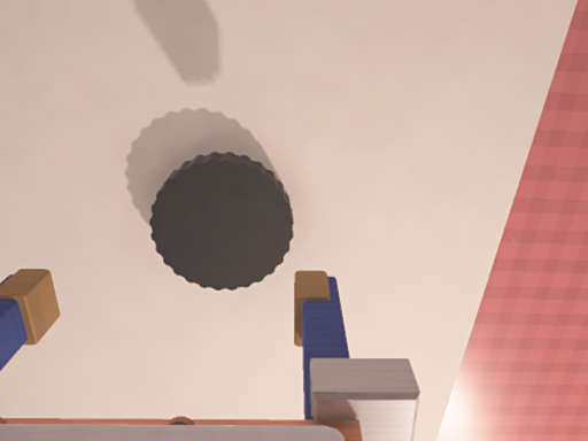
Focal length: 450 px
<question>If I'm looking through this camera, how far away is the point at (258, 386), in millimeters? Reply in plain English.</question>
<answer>Seen from the camera, the point at (258, 386) lies at a depth of 215 millimeters.</answer>
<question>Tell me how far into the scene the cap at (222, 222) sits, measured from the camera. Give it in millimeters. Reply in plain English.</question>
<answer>The camera sees the cap at (222, 222) at a depth of 169 millimeters.</answer>
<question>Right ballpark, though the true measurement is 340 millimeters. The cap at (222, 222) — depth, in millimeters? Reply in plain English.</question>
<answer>The distance from the camera to the cap at (222, 222) is 340 millimeters.</answer>
